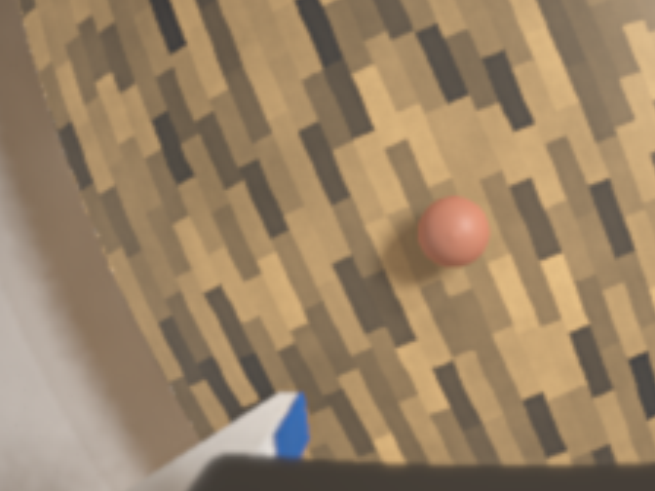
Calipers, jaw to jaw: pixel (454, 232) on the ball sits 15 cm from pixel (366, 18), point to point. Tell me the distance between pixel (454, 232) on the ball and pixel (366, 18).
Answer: The answer is 15 cm.
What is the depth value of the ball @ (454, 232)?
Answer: The depth is 32 cm.
